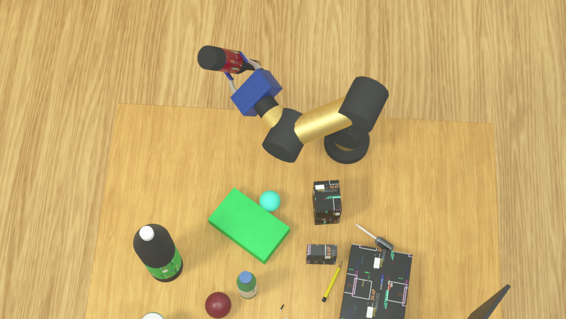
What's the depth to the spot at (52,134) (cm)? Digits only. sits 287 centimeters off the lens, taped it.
287
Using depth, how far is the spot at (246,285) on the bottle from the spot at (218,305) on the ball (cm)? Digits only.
10
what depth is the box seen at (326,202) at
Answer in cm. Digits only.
194
